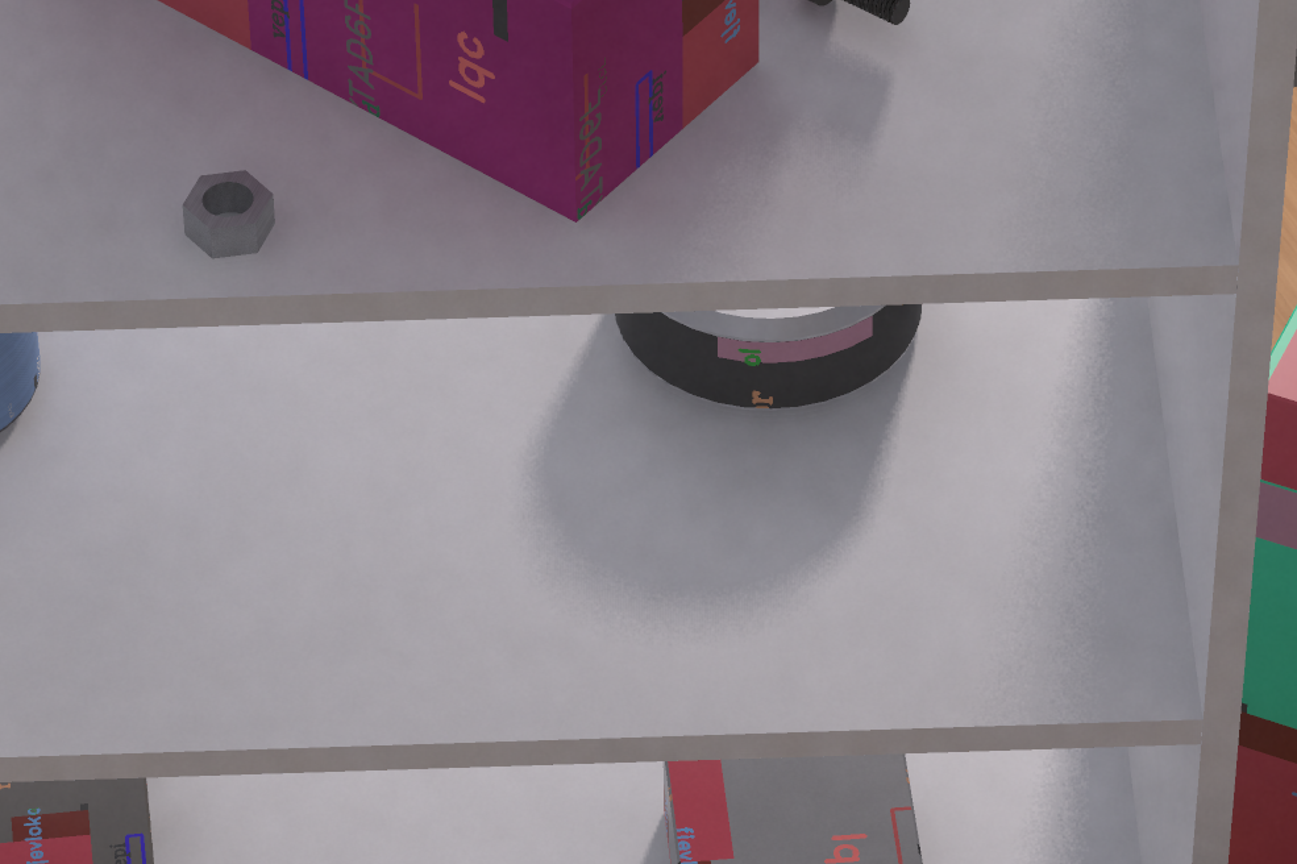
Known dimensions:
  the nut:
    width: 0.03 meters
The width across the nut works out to 0.03 meters.
